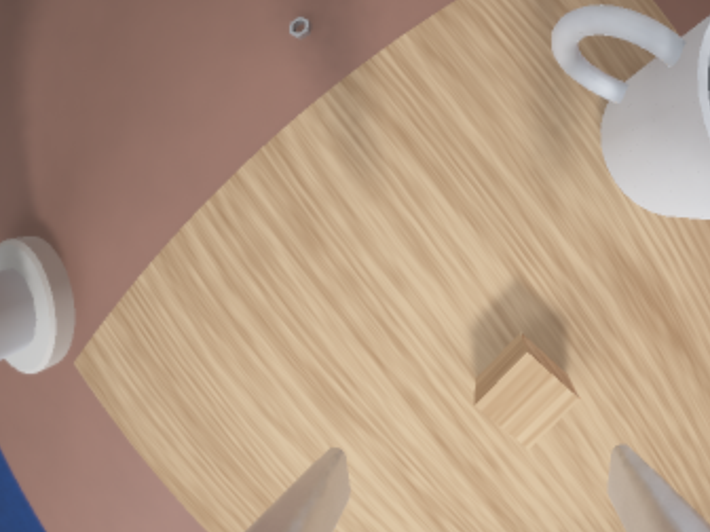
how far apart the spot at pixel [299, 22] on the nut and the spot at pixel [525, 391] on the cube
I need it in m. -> 0.206 m
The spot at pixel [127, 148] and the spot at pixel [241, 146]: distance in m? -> 0.078 m
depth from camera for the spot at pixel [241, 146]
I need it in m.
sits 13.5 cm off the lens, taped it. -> 0.135 m
